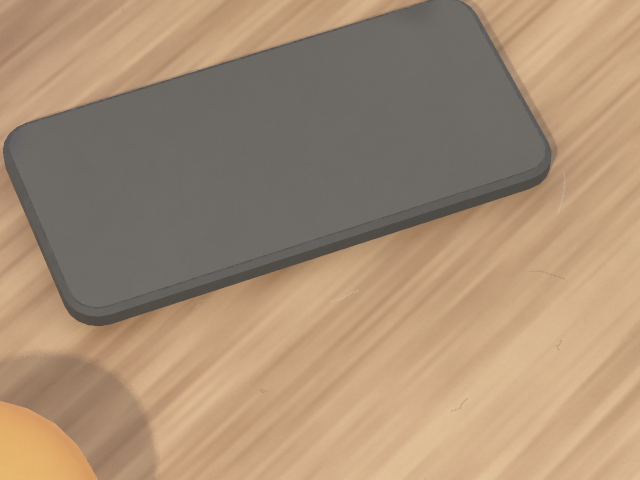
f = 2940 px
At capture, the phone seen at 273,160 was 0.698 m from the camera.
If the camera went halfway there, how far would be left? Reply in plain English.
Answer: That would be 0.349 m.
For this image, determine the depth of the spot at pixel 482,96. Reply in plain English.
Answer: Depth: 0.71 m.
